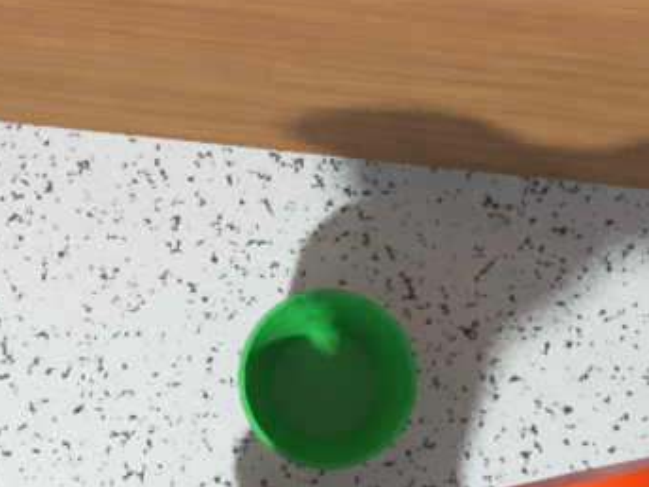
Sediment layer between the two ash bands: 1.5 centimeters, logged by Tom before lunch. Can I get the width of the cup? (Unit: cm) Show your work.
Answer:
Depth ≈ 87.0 cm
Endpoints: (238, 379), (416, 379)
Span in pixels = 416 − 238 = 178 px
Focal length ≈ 1780 px
Real span = depth × span in pixels / focal length = 87.0 × 178 / 1780 = 8.7 cm
